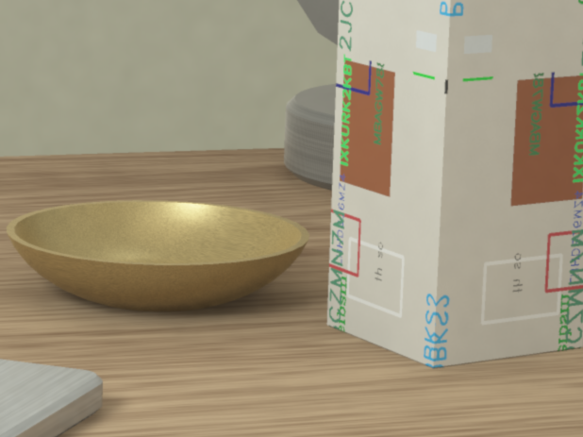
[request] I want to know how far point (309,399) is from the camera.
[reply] 88.1cm
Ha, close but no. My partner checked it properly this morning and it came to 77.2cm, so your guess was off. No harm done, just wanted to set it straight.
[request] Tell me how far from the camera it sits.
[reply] 77.2cm
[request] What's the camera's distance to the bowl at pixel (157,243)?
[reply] 92.5cm
